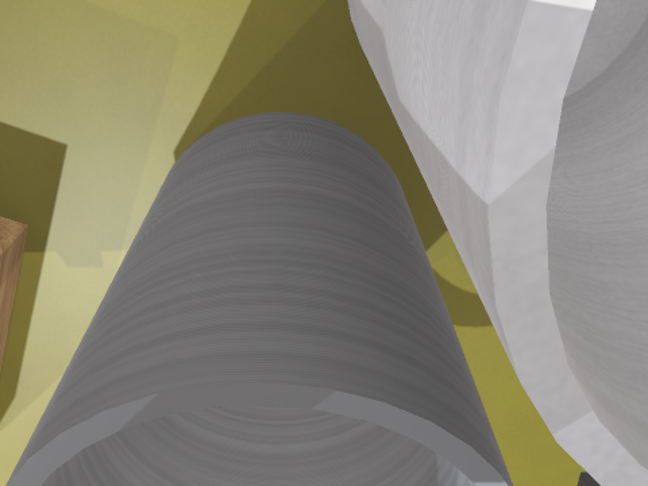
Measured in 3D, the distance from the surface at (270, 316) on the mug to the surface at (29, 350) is 13.3 centimeters.
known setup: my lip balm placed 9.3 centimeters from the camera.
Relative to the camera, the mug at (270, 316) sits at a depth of 6.9 centimeters.
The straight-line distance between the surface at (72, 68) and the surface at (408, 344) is 10.6 centimeters.
